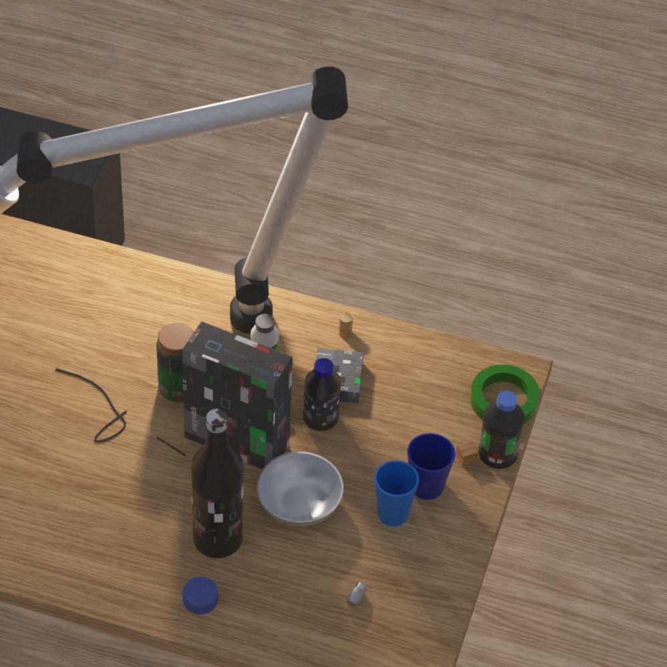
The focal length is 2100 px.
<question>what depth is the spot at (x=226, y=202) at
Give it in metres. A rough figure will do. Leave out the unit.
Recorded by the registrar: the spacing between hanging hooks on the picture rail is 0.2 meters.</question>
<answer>4.7</answer>
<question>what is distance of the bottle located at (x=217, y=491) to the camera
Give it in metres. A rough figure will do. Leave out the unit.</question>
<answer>3</answer>
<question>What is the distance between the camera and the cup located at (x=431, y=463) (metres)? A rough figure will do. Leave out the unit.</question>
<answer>3.3</answer>
